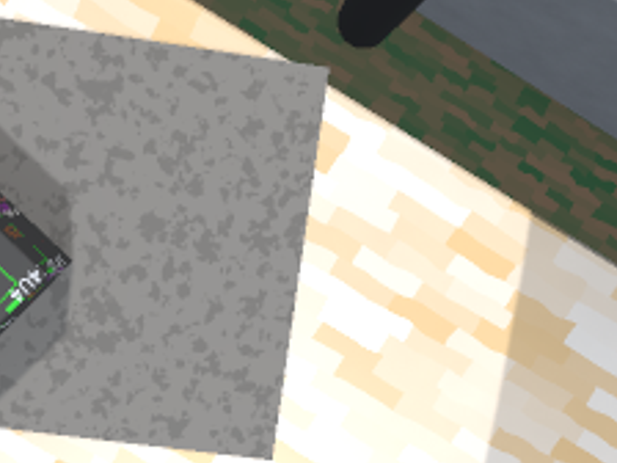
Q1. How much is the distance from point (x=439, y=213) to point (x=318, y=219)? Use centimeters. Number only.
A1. 6

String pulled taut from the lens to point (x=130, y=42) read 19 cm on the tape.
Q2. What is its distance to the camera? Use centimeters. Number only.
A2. 19

